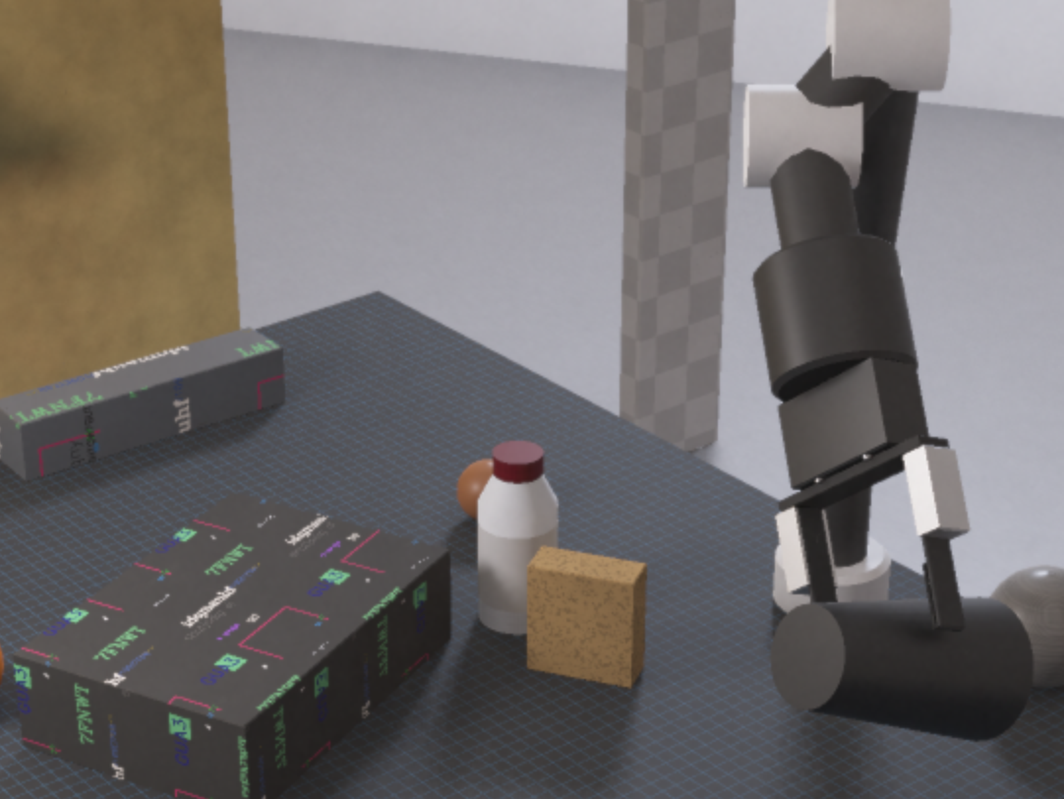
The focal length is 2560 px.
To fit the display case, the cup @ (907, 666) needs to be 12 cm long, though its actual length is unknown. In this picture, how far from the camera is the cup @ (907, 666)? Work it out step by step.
True size ≈ 12.9 cm
Edges: (771, 669), (1033, 669)
Size in pixels = 1033 − 771 = 262 px
Depth = focal length × true size / size in pixels = 2560 × 12.9 / 262 = 126.0 cm
